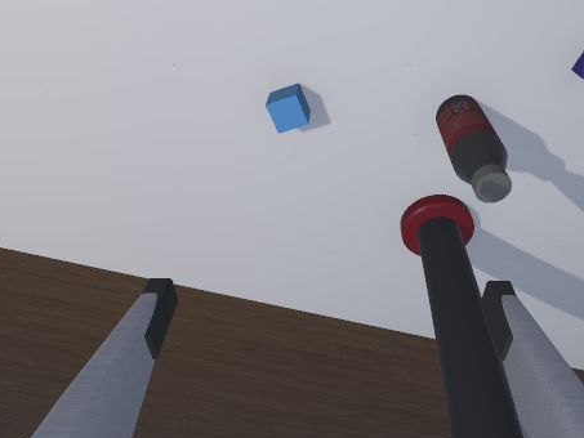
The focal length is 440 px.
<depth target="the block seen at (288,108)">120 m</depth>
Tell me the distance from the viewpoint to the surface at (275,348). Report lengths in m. 1.809 m.
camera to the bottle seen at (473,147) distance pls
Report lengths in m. 0.362 m.
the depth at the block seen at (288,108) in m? 120 m can't be right. It looks like about 0.437 m.
